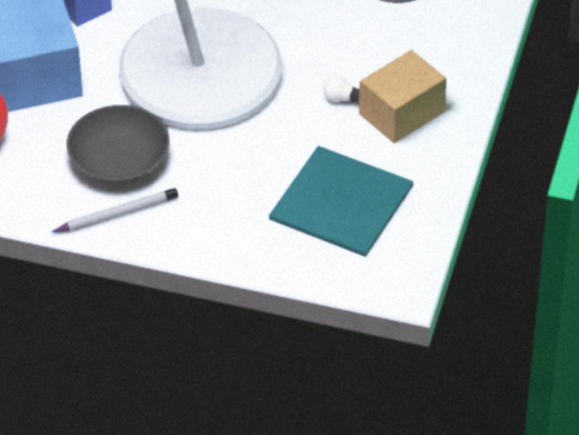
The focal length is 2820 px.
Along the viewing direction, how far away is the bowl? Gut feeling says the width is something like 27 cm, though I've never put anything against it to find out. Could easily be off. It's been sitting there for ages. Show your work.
Actual size ≈ 9.4 cm
Edges: (66, 143), (169, 143)
Apparent size = 169 - 66 = 103 px
Depth = focal length × actual size / apparent size = 2820 × 9.4 / 103 = 257.4 cm
